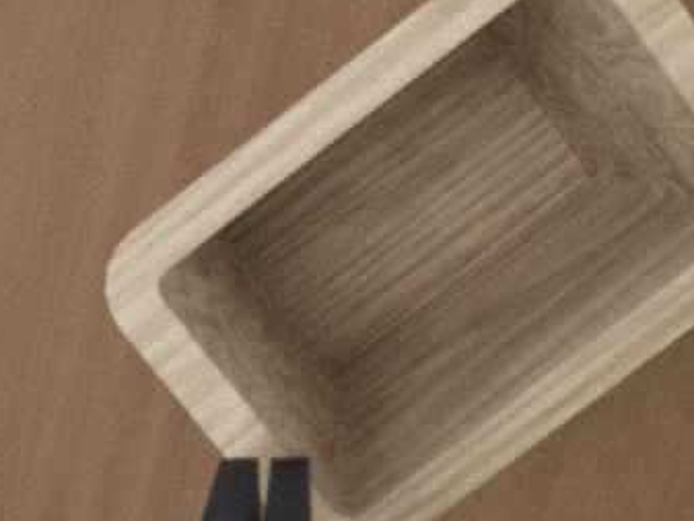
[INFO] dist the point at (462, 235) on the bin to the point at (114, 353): 9.5 cm
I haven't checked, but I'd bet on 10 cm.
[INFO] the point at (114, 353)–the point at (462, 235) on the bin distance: 9.5 cm
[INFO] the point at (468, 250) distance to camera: 17.9 cm
